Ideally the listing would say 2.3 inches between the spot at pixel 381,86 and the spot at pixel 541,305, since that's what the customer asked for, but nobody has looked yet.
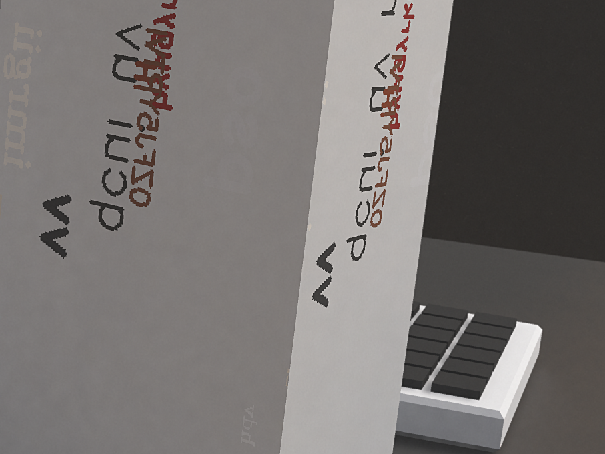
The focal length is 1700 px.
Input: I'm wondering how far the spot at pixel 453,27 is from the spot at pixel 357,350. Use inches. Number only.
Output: 29.5
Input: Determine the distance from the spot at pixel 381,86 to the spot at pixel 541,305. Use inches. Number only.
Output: 15.8
